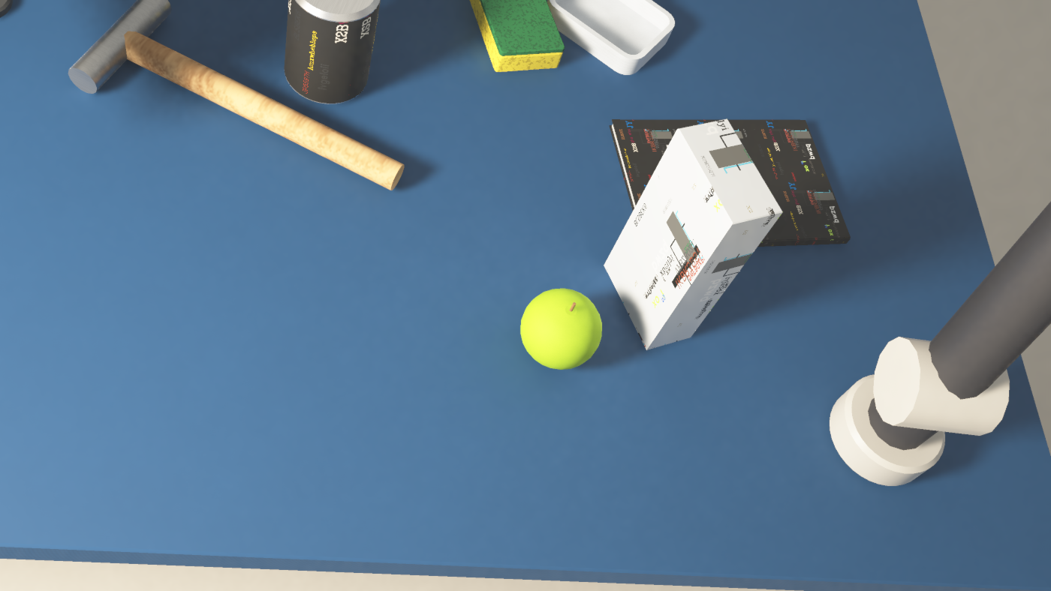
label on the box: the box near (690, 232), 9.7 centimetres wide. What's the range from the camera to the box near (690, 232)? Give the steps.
Actual size ≈ 9.7 cm, as given
Endpoints: (639, 199), (738, 272)
Apparent size = √((738 - 639)² + (272 - 199)²) = 123 px
Focal length ≈ 1110 px
Depth = focal length × actual size / apparent size = 1110 × 9.7 / 123 = 87.5 cm
